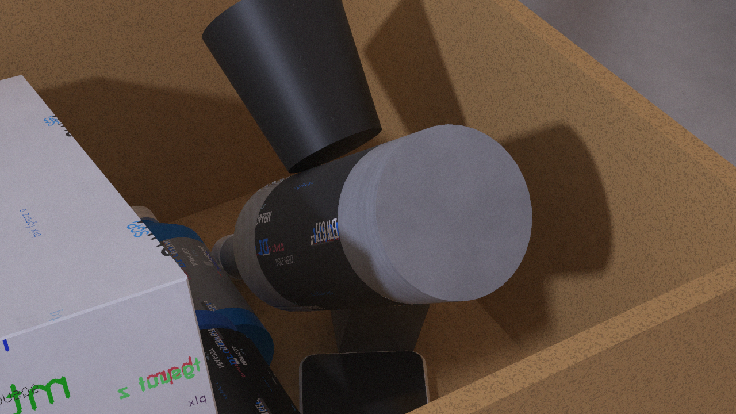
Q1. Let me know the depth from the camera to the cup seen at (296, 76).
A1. 602 millimeters.

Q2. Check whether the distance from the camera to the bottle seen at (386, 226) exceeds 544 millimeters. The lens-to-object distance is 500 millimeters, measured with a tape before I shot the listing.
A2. No.

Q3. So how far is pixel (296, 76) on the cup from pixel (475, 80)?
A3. 125 millimeters.

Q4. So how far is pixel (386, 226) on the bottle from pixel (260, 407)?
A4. 138 millimeters.

